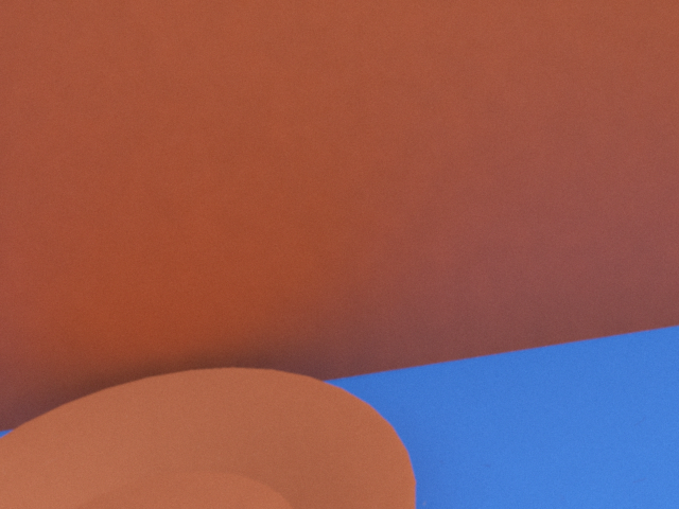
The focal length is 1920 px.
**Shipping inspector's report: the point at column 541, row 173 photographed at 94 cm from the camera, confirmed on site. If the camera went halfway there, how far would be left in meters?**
0.47 m.

